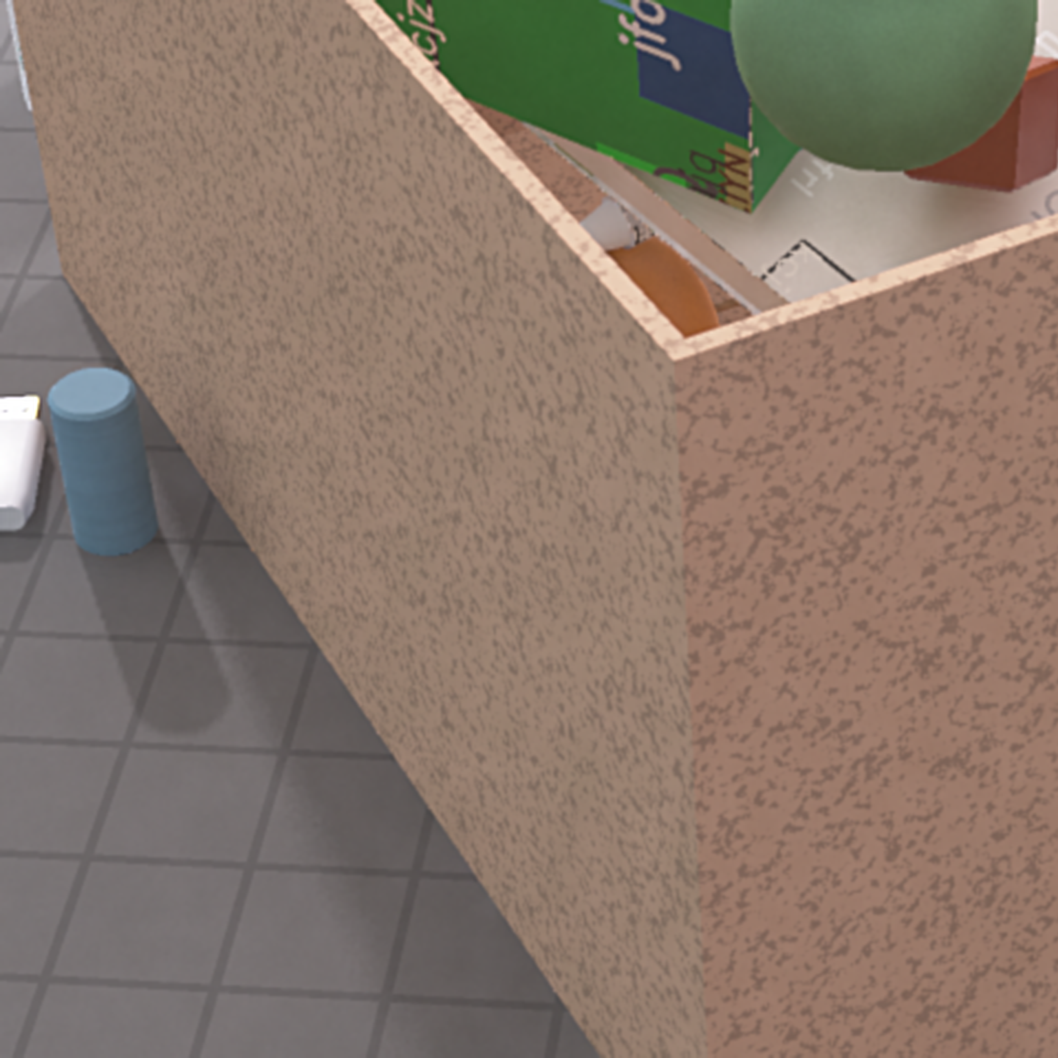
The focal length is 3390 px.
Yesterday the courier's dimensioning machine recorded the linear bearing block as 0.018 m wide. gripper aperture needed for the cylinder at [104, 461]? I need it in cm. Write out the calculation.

Depth ~ 85.9 cm
Edge pixels: (62, 469), (145, 454)
Apparent size = sqrt((145 - 62)**2 + (469 - 454)**2) = 84 px
Real size = depth * apparent size / focal length = 85.9 * 84 / 3390 = 2.1 cm
